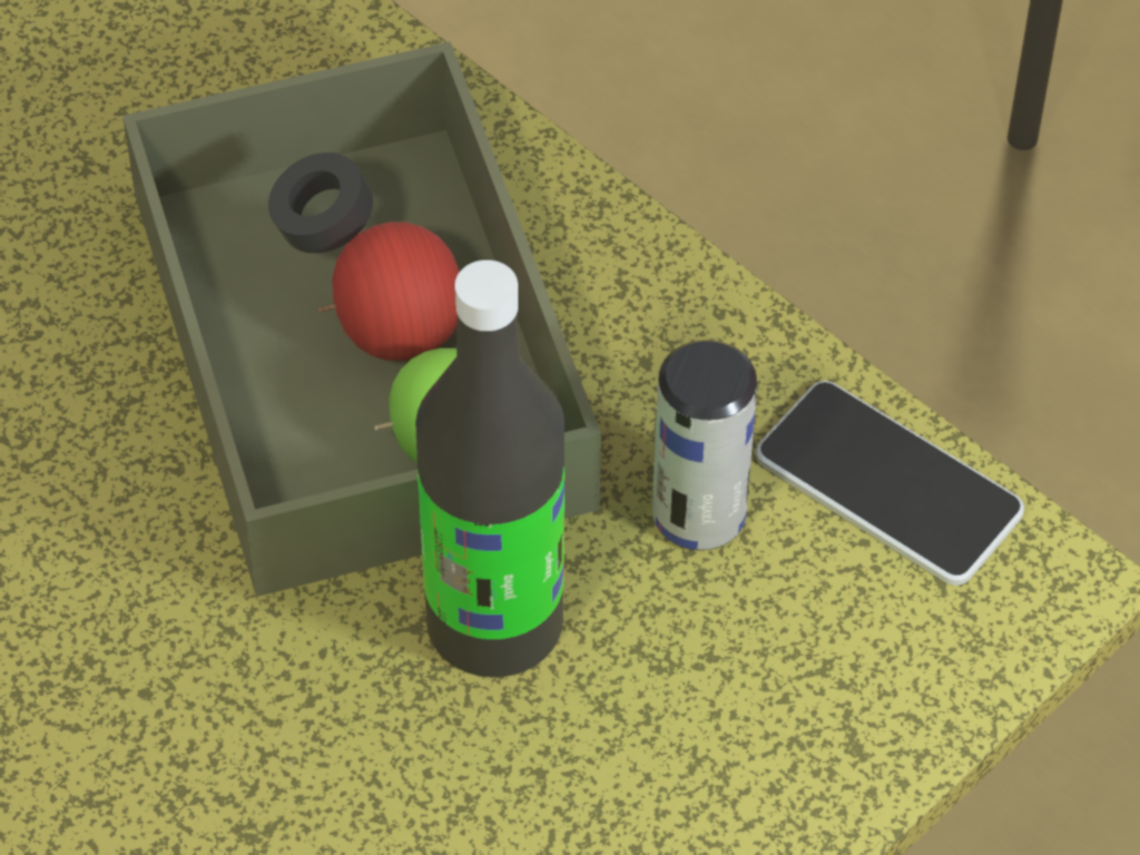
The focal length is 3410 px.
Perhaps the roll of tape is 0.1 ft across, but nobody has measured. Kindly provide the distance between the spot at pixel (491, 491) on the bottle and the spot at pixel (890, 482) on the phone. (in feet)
1
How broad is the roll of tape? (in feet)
0.2
